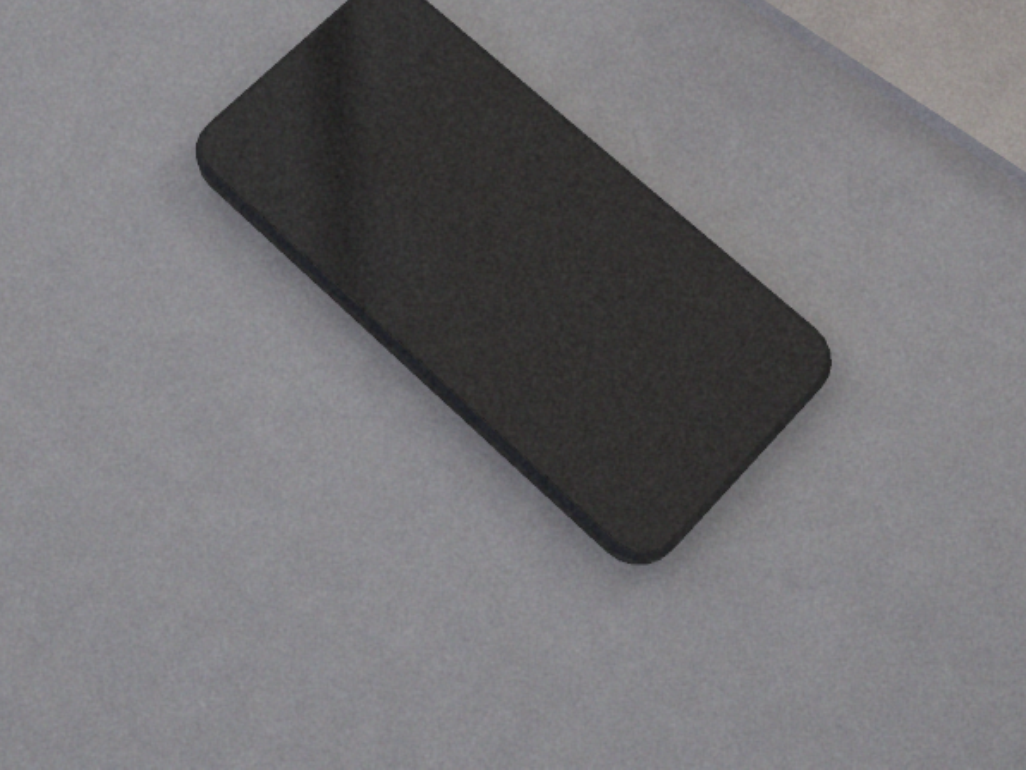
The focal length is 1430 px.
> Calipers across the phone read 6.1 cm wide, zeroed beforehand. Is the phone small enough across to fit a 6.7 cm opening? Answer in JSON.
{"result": true}
